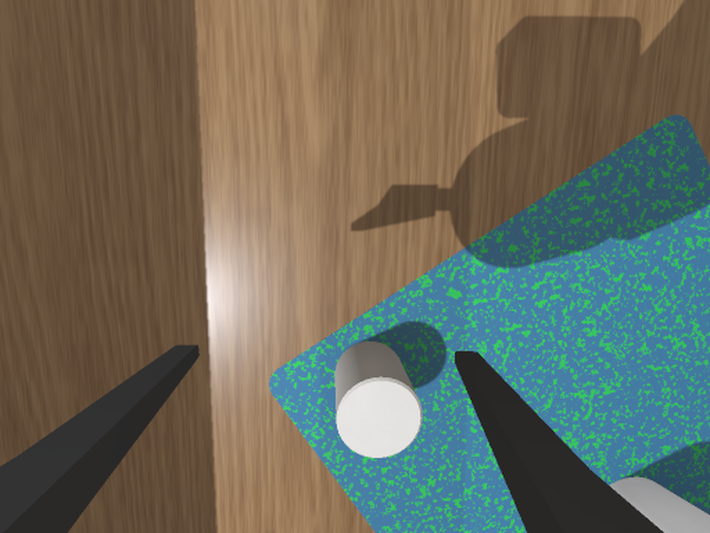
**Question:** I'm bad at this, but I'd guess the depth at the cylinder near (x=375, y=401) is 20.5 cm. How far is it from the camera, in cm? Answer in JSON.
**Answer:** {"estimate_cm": 18.5}

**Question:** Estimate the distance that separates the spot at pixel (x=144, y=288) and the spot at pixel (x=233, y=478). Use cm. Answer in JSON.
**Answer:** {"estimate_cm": 13.9}

